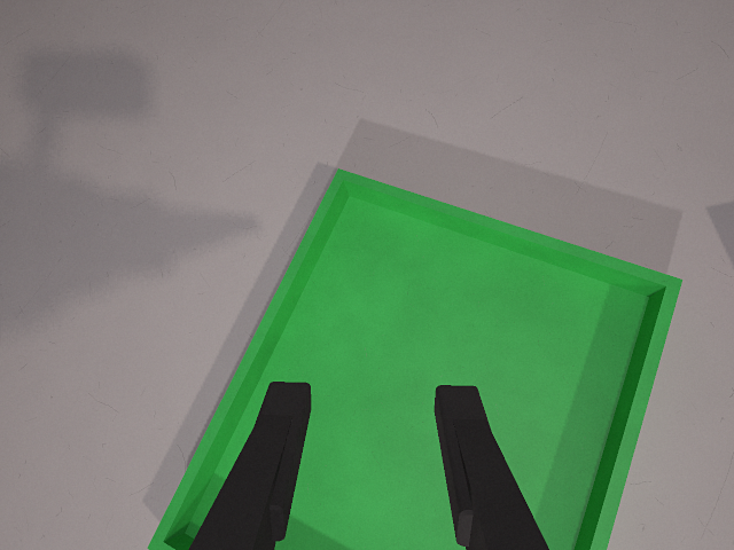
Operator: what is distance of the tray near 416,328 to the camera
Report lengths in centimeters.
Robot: 25 cm.
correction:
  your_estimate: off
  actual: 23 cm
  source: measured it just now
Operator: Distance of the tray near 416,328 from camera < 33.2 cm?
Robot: Yes.
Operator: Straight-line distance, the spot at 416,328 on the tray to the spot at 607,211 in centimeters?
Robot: 11.4 cm.
